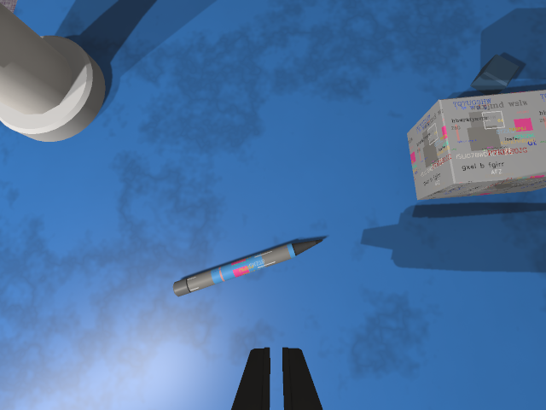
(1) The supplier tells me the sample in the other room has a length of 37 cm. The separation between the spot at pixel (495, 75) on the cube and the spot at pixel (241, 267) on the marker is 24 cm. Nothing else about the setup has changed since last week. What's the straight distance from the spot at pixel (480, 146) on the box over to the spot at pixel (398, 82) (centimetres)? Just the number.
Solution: 10
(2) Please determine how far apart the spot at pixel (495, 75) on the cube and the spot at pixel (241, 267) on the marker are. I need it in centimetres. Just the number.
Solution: 24
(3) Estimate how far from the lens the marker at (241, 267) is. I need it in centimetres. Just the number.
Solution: 22
